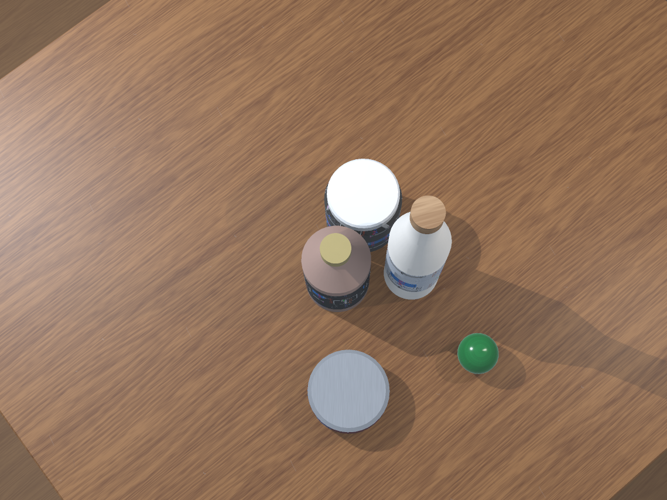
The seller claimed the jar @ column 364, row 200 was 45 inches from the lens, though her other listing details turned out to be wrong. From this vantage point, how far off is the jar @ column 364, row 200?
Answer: 36.7 inches.
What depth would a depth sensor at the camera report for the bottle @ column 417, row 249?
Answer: 33.1 inches.
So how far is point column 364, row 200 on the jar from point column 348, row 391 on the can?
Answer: 7.8 inches.
